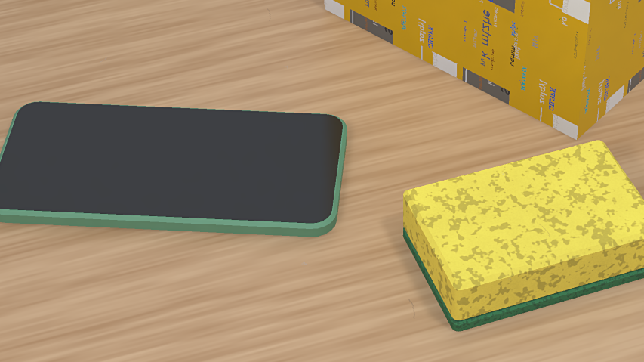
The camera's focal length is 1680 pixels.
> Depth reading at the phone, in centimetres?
76.6
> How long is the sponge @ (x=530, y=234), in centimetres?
10.1
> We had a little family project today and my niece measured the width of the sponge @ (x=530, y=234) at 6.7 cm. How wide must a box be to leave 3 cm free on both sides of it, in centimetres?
12.7
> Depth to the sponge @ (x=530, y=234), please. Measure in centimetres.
71.2
